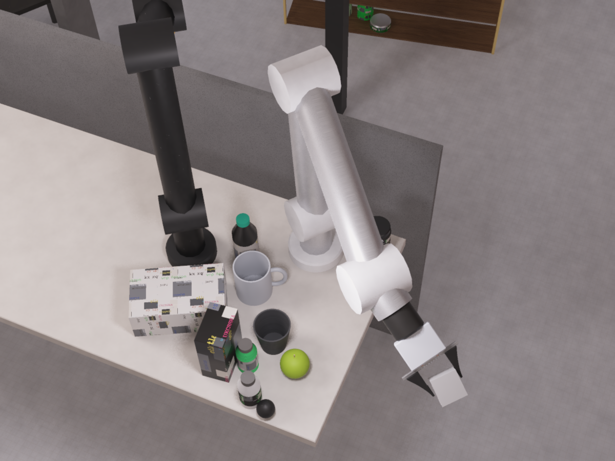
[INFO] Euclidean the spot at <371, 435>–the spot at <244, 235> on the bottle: 1.02 metres
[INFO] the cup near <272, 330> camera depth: 2.1 metres
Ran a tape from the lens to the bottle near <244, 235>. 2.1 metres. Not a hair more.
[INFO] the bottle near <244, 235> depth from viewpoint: 2.1 metres
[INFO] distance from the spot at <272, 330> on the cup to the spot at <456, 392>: 0.51 metres
